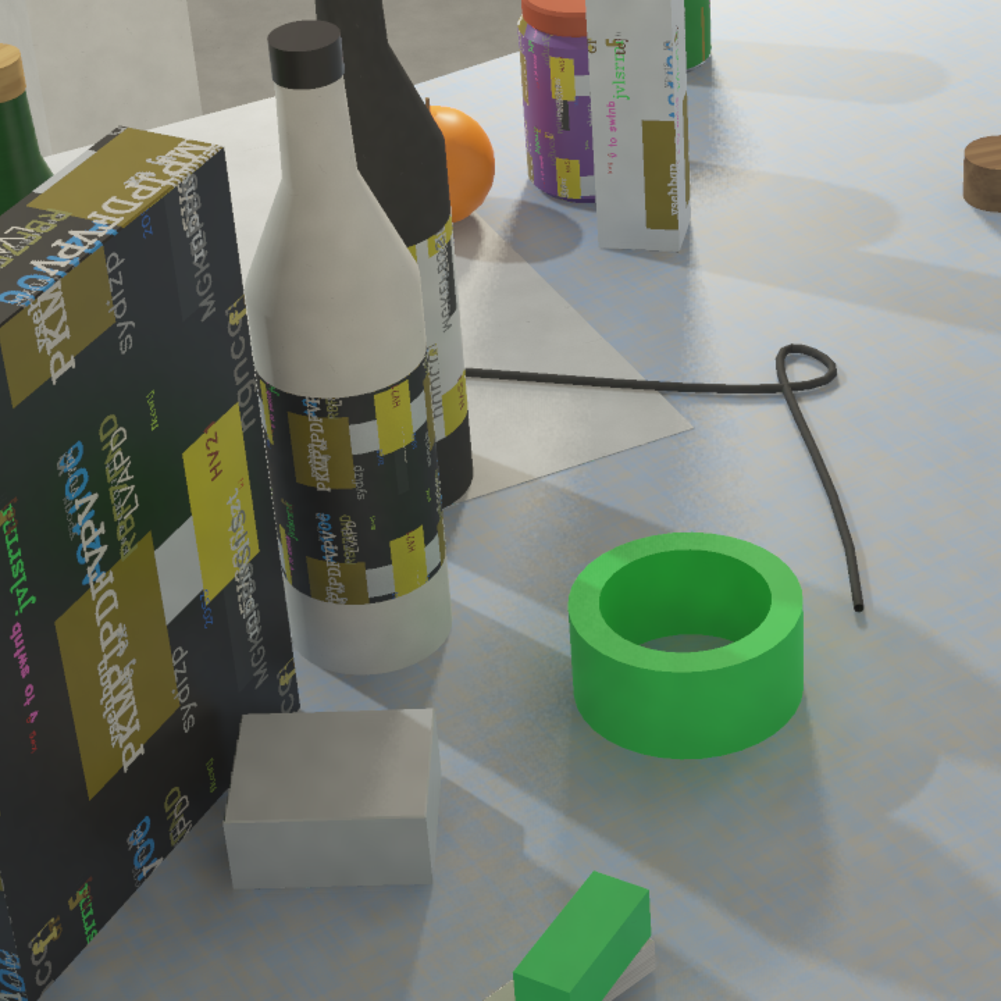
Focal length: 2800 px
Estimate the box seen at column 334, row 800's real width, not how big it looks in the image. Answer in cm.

8.7 centimeters.

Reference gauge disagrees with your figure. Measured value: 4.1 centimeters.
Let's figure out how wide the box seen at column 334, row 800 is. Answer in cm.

4.1 centimeters.

